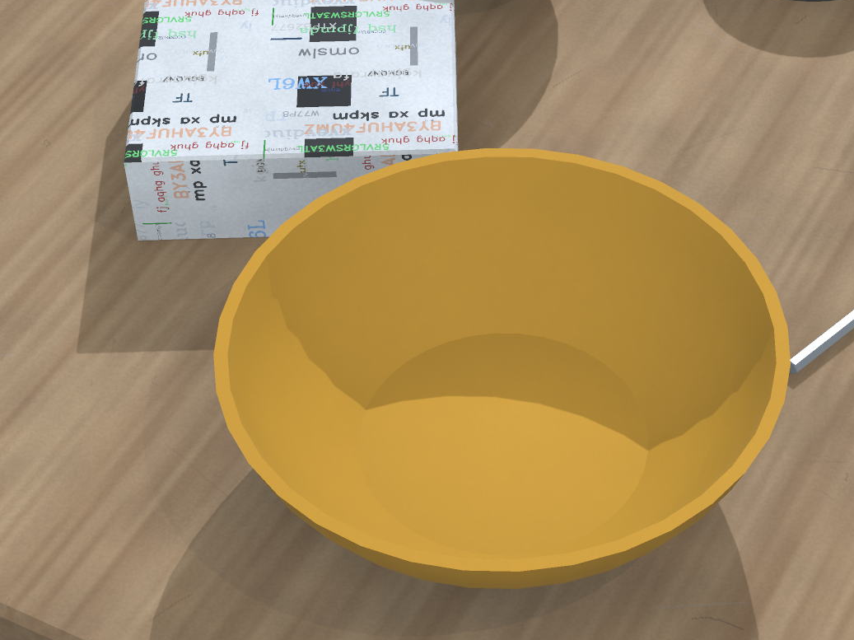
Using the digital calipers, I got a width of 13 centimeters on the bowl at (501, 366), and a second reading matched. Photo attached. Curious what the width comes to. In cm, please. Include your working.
Actual span = 13.0 cm (your figure)
Answer: 13.0 cm
